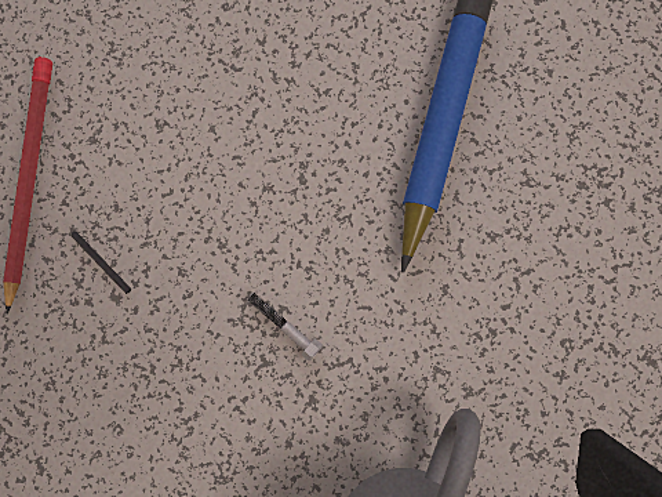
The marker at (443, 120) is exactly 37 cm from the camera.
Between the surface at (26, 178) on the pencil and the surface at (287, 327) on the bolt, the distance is 17 cm.
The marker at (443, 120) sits 37 cm from the camera.
